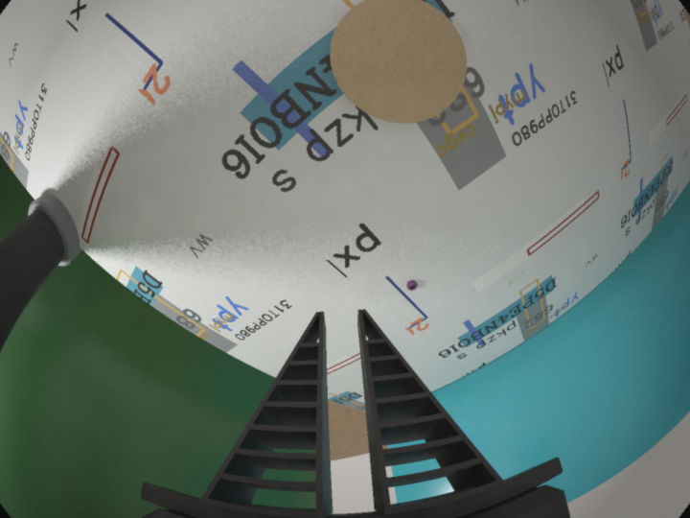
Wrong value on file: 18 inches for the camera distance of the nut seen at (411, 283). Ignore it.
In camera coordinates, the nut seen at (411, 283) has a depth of 9.8 inches.
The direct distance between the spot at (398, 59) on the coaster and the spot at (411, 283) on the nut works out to 7.6 inches.
